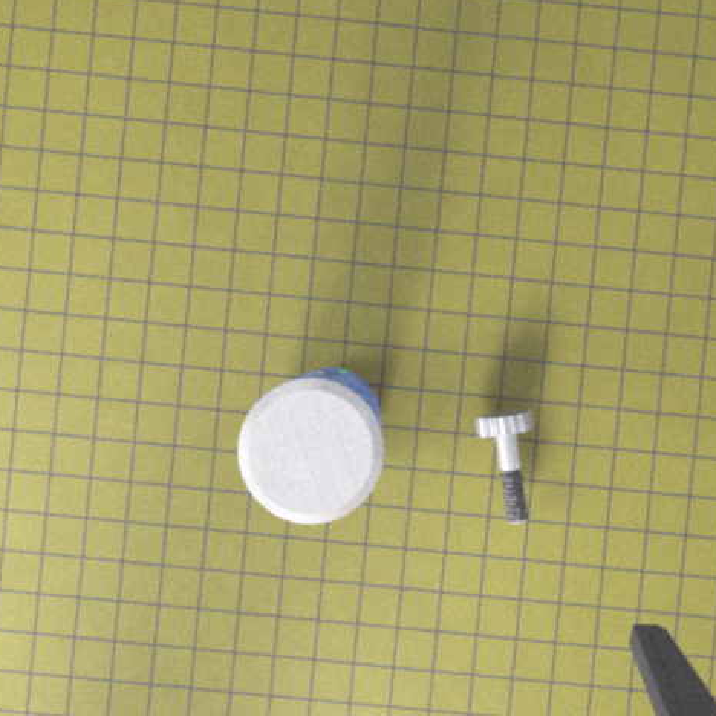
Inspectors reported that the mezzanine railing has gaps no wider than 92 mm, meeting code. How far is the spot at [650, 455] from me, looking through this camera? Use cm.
40.1 cm
